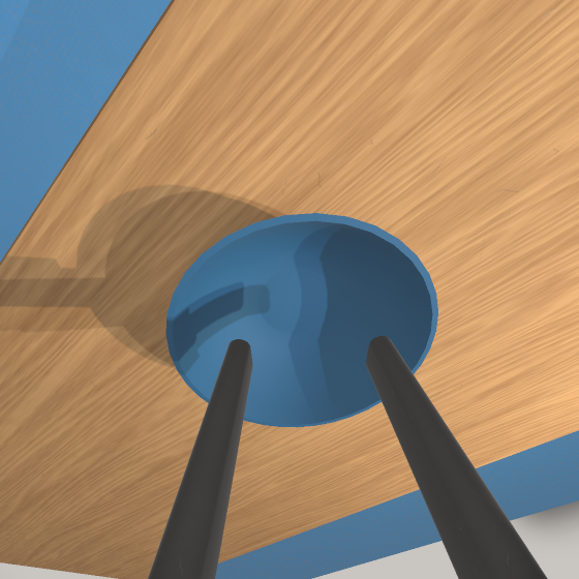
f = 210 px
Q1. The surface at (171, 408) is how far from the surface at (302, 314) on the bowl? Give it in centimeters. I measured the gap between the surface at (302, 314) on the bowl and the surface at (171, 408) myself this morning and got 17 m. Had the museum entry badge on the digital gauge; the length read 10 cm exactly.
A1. Roughly 17.1 cm. The 17 m figure must have the wrong number or unit.

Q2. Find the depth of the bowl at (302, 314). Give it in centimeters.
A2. 16.5 cm.

